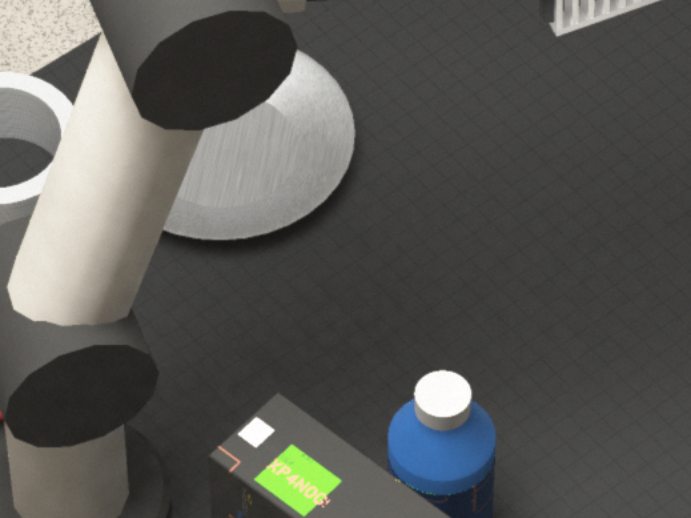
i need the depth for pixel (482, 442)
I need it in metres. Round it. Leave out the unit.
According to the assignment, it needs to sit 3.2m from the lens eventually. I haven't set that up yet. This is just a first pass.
2.4
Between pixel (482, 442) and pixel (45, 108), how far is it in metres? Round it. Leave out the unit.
0.4
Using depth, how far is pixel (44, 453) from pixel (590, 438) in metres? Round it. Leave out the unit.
0.3
